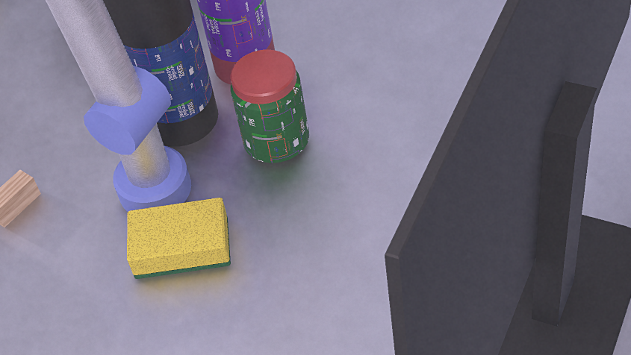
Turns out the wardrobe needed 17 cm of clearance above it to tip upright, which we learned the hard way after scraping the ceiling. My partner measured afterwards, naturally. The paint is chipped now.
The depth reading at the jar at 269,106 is 118.2 cm.
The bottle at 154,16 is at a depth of 113.8 cm.
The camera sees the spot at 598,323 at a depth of 107.3 cm.
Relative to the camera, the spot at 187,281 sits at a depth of 116.6 cm.
